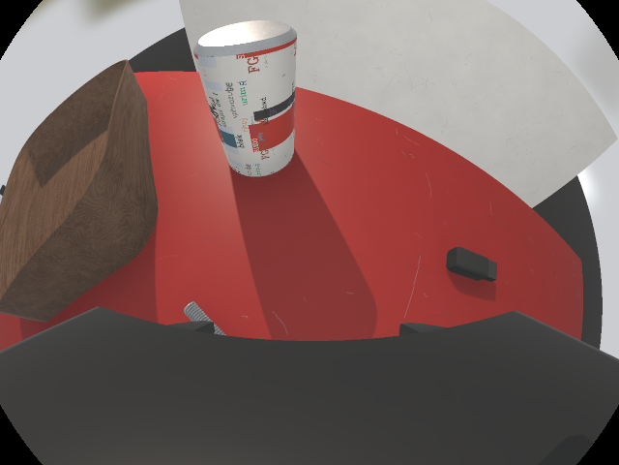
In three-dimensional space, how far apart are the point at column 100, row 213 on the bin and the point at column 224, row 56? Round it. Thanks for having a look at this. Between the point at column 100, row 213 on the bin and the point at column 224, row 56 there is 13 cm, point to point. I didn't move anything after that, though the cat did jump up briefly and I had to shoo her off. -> 13 cm
